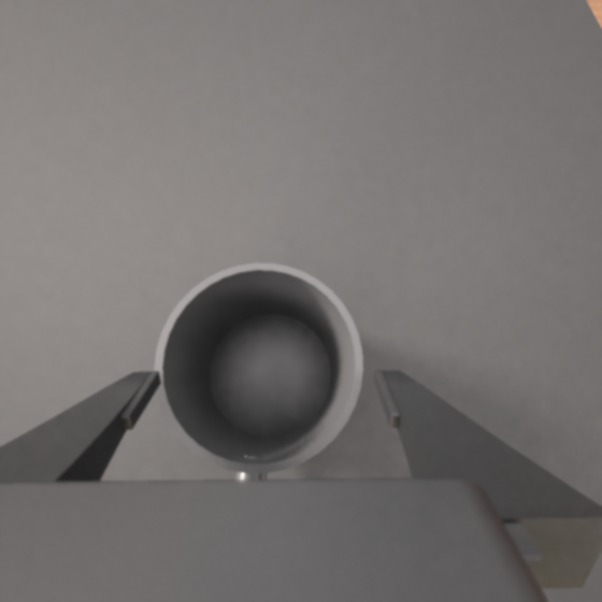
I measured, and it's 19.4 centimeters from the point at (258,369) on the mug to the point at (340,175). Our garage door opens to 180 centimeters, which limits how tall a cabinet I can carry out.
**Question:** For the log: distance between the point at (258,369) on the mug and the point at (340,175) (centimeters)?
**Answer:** 19.4 centimeters

